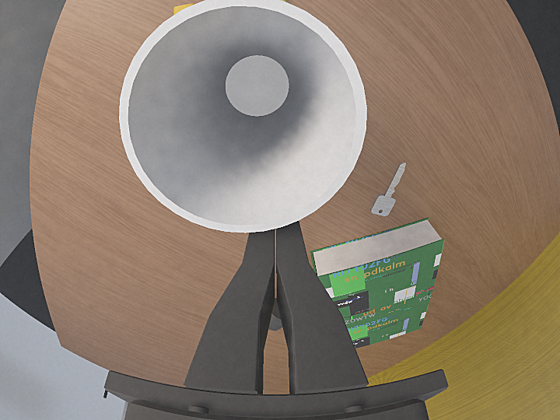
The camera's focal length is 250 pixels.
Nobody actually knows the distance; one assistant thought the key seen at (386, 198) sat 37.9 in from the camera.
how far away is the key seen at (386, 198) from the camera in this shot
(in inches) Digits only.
7.9
